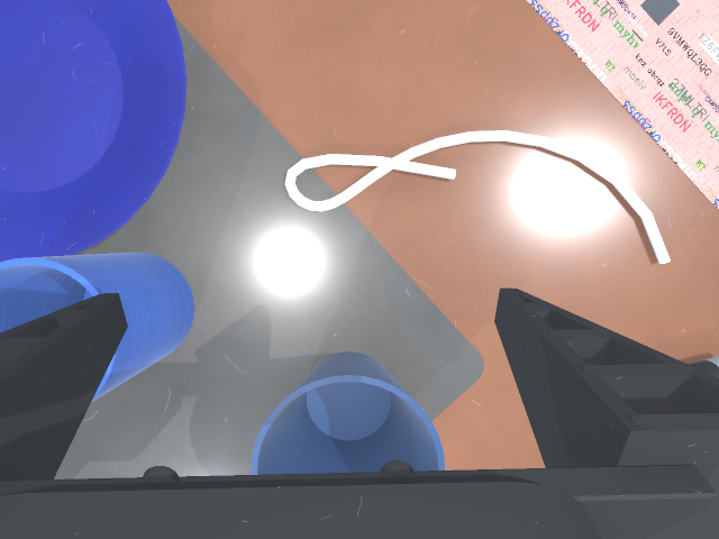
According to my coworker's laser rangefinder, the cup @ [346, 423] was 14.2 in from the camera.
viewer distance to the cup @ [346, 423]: 14.2 in
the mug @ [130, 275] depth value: 11.1 in
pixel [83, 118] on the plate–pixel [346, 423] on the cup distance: 11.8 in
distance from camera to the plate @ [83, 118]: 13.5 in
